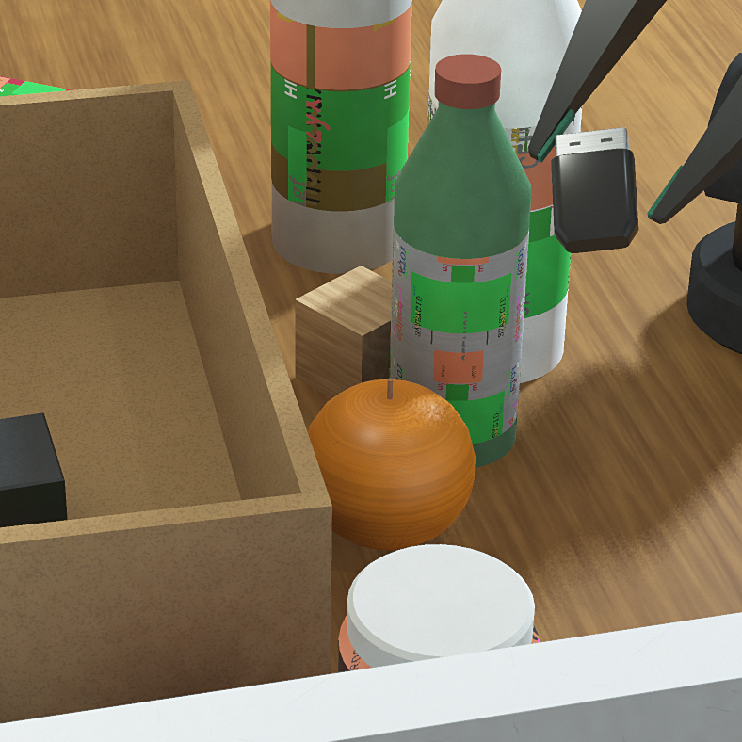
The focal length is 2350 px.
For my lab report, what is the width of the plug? Approx. 3.1 cm
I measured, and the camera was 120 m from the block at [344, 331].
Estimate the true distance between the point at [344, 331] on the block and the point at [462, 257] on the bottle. Approx. 10.9 cm
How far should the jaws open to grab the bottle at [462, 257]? Approx. 6.3 cm
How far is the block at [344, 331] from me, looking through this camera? It looks closer to 117.8 cm, so I'd double-check that 120 m.
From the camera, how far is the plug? Approx. 88 cm
